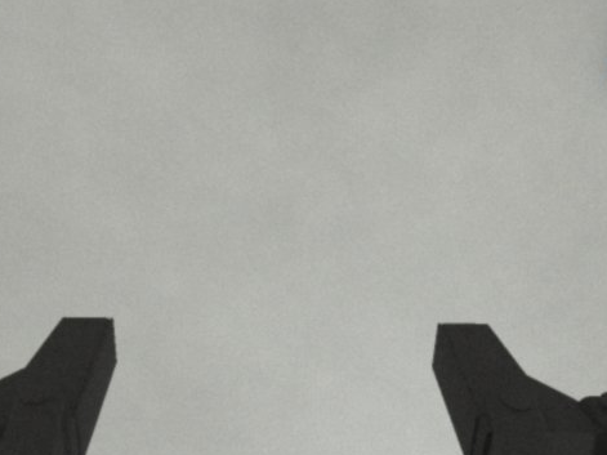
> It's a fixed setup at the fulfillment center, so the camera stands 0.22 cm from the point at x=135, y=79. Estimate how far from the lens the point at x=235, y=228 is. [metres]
0.245 m
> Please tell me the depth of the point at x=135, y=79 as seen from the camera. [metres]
I think there's been a mix-up: it looks like 0.221 m, not 0.22 cm.
